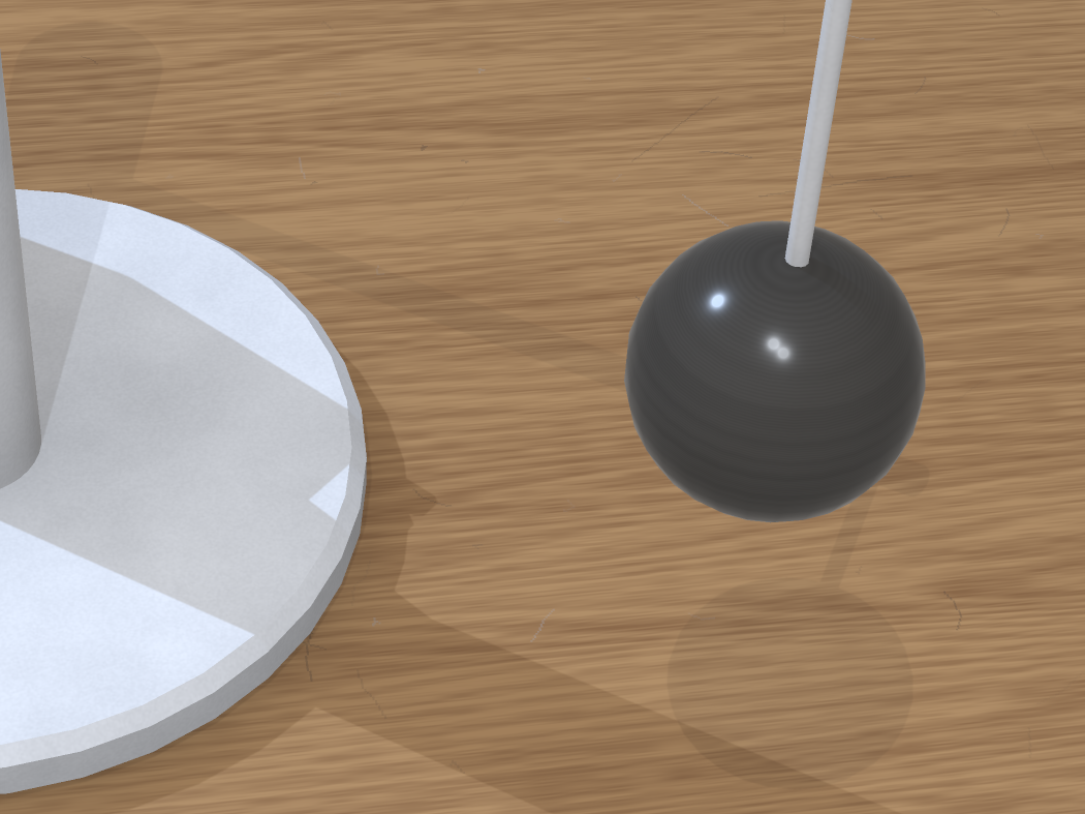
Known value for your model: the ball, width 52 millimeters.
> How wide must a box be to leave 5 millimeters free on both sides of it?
62 millimeters
